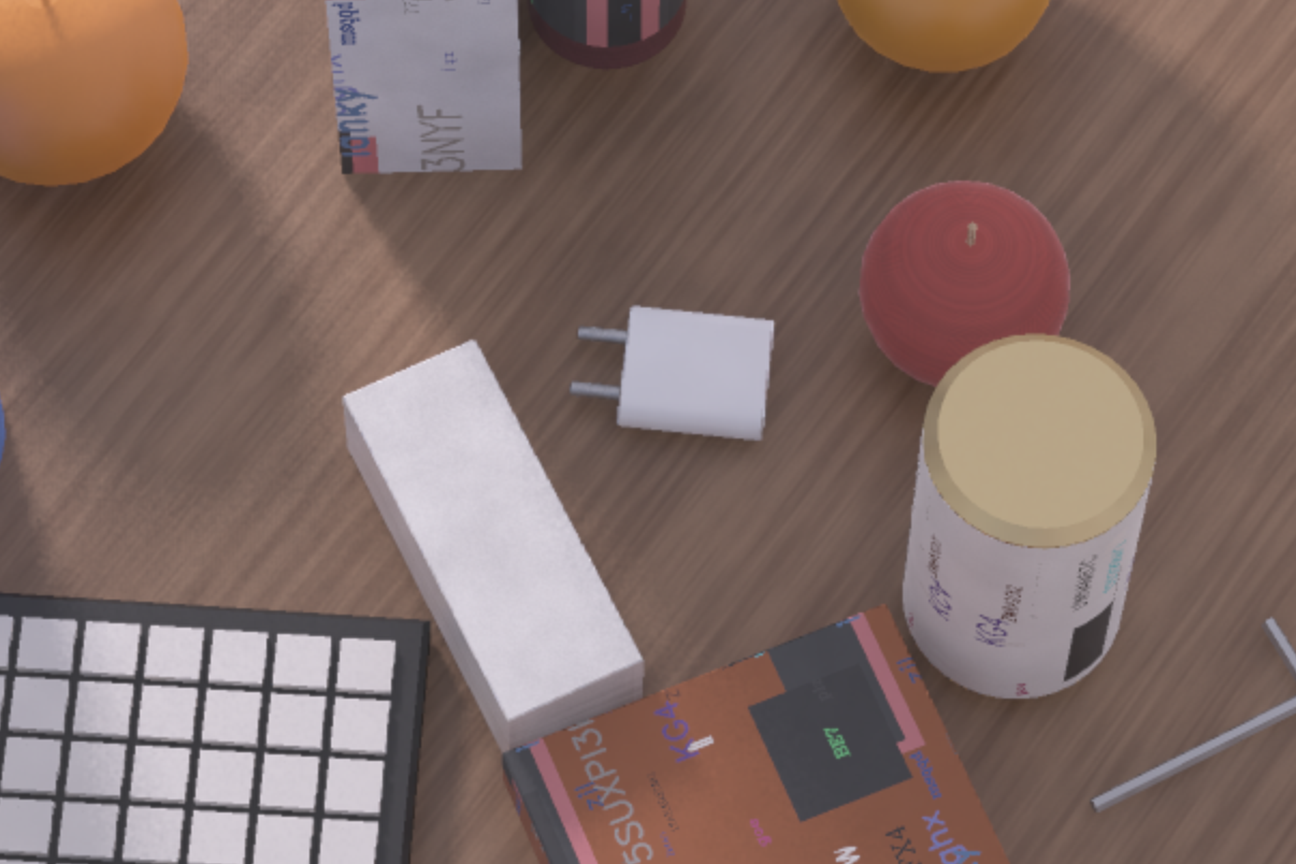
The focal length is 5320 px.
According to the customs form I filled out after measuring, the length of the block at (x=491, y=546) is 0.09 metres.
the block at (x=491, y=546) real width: 0.04 metres
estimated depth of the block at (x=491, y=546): 1.19 metres
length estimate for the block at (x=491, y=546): 0.09 metres
